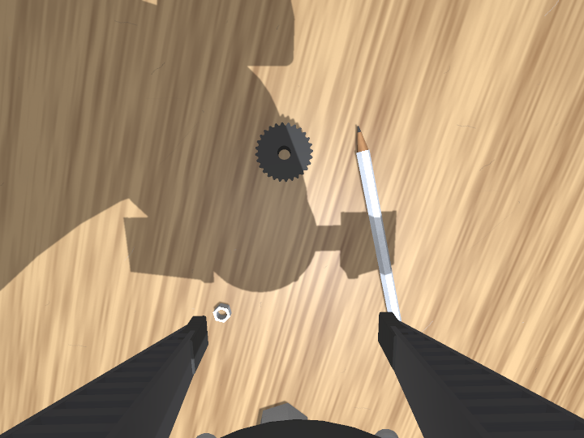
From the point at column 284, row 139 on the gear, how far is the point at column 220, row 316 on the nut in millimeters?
117 millimetres.
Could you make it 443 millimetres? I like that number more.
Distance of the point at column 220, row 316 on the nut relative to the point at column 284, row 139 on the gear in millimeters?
117 millimetres.
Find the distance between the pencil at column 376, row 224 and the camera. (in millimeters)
157 millimetres.
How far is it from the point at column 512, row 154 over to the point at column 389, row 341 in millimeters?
137 millimetres.
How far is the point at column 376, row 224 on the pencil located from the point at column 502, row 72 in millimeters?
111 millimetres.
